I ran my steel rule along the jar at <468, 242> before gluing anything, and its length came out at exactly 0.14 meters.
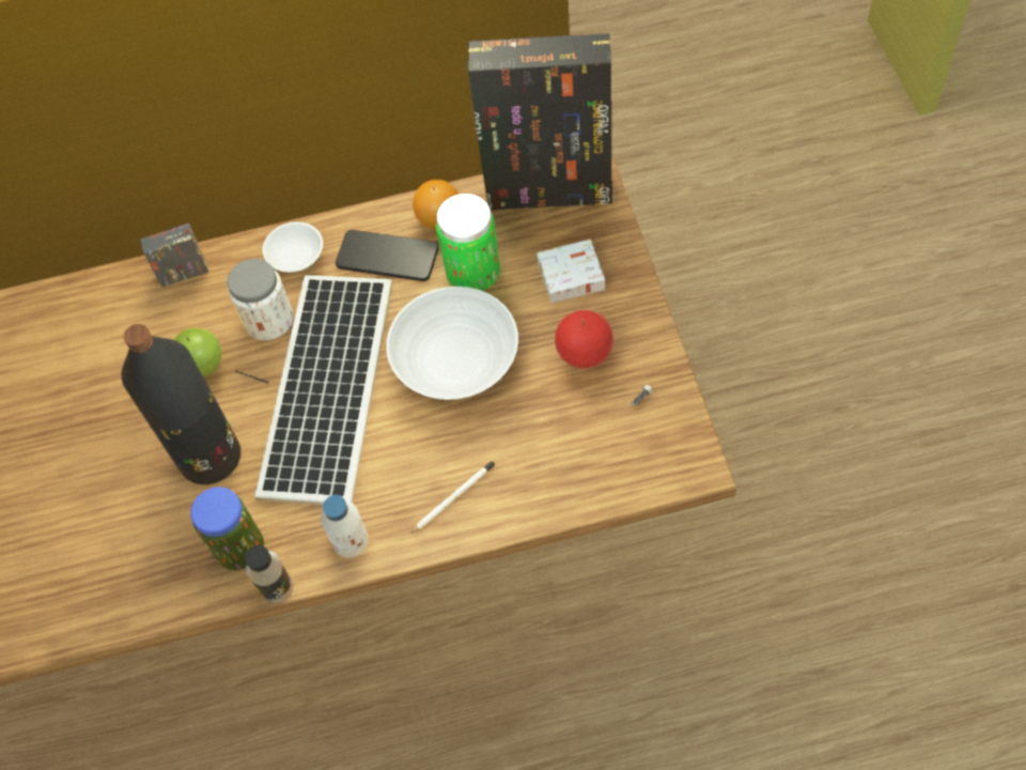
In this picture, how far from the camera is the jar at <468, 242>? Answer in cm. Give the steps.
True span ≈ 14.0 cm (your figure)
Edge pixels: (460, 194), (474, 288)
Span in pixels = √((474 - 460)² + (288 - 194)²) = 95 px
Focal length ≈ 1290 px
Distance from the camera = focal length · true span / span in pixels = 1290 · 14.0 / 95 = 190.1 cm
